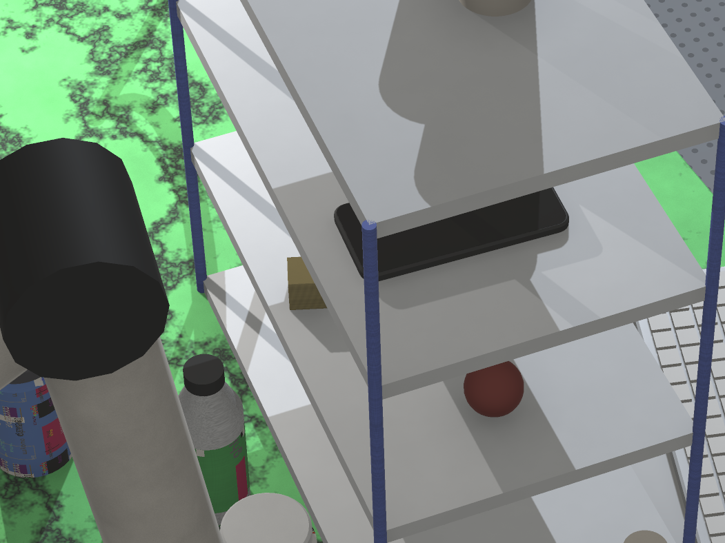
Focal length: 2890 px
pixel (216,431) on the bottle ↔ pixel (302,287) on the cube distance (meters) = 0.13
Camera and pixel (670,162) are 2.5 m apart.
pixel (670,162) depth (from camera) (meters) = 2.5
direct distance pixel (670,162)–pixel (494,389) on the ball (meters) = 0.51
